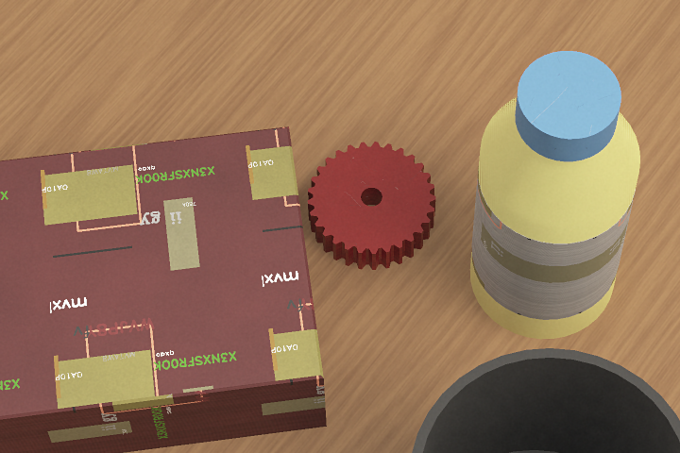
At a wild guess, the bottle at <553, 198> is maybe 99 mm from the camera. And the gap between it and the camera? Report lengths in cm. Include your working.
Actual size ≈ 4.7 cm
Edge pixels: (477, 186), (632, 203)
Apparent size = √((632 − 477)² + (203 − 186)²) = 156 px
Focal length ≈ 2070 px
Distance from the camera = focal length × actual size ÷ apparent size = 2070 × 4.7 ÷ 156 = 62.4 cm
